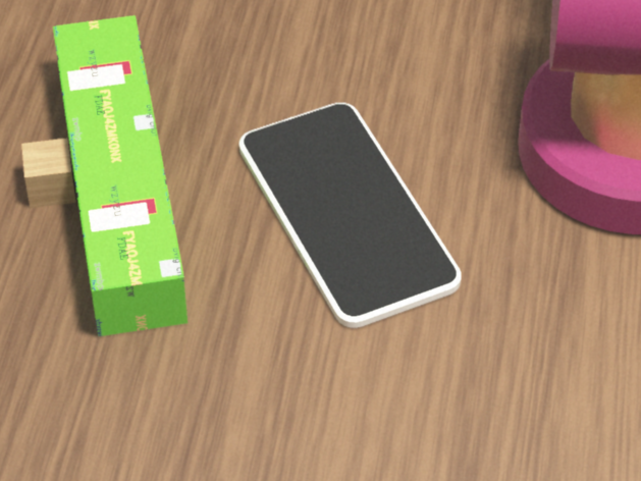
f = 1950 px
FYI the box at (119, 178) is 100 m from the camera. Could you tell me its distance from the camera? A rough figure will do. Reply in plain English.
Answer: That 100 m doesn't fit this picture. I'd estimate 103 centimetres.
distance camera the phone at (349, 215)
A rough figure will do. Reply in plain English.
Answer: Approximately 105 centimetres.
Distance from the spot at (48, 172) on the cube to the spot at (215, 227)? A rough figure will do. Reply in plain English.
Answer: My estimate is 9 centimetres.
